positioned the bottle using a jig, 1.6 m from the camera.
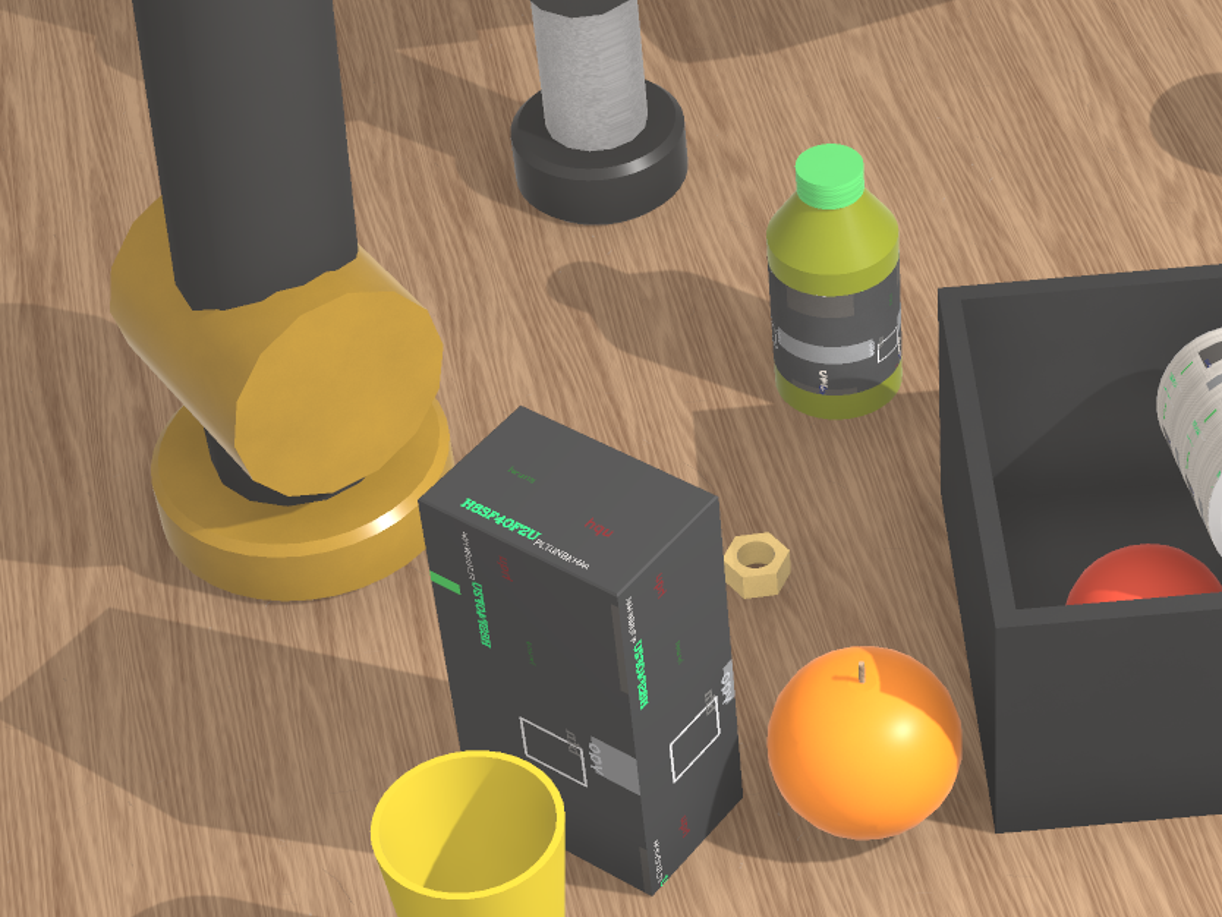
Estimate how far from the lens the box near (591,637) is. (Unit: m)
approximately 1.3 m

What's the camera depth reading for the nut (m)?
approximately 1.6 m

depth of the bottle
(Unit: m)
1.6 m

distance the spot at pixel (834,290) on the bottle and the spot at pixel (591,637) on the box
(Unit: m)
approximately 0.3 m

